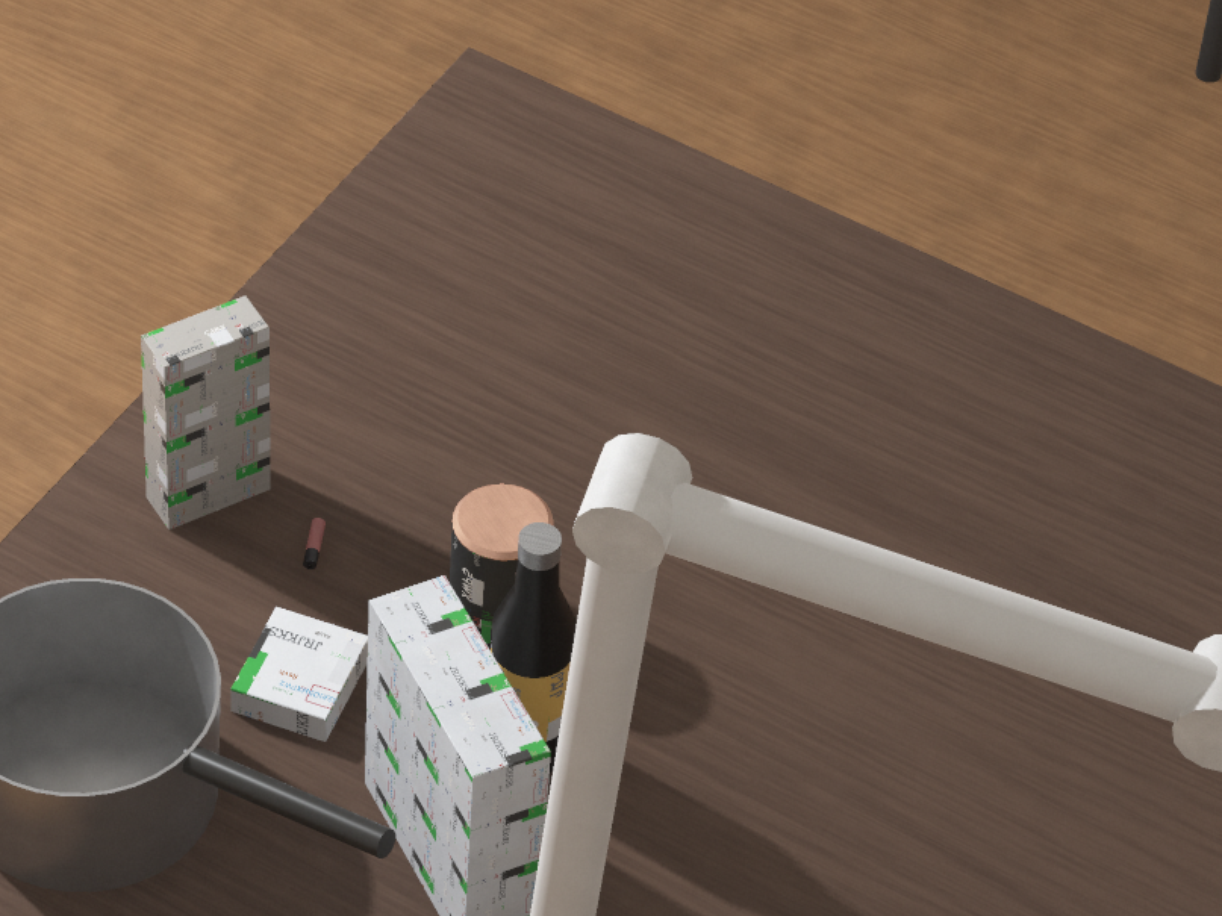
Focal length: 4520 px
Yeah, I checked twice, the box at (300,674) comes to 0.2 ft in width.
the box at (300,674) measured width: 0.2 ft
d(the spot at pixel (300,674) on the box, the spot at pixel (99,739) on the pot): 0.4 ft
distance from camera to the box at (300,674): 8.2 ft
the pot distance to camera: 8.1 ft
